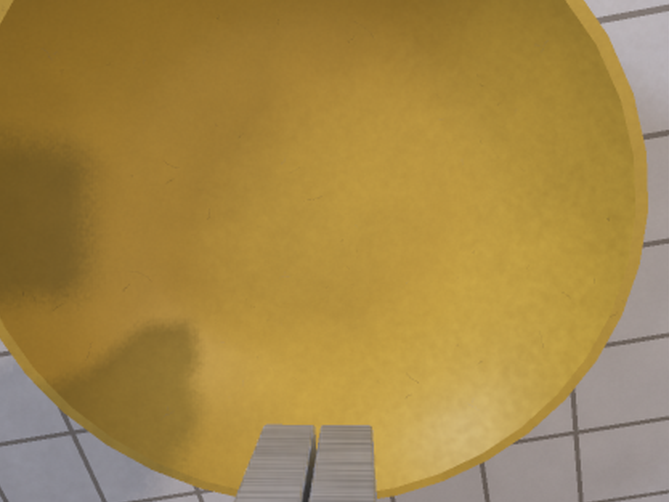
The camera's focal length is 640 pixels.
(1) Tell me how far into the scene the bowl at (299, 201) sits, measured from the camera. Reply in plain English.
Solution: I'd estimate 7.2 inches.
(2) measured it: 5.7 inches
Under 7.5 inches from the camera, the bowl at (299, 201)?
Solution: Yes.
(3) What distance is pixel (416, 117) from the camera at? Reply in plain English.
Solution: It's 5.3 inches away.
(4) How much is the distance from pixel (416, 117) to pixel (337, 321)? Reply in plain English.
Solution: It comes to 2.1 inches.
